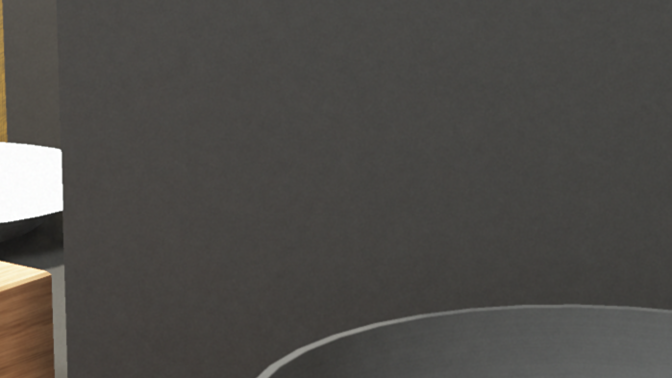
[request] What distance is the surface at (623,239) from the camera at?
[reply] Somewhere near 72.3 centimeters.
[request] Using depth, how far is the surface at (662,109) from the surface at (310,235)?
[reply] About 12.8 centimeters apart.
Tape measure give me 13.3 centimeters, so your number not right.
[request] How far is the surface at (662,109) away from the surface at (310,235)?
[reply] Straight line: 13.3 centimeters.
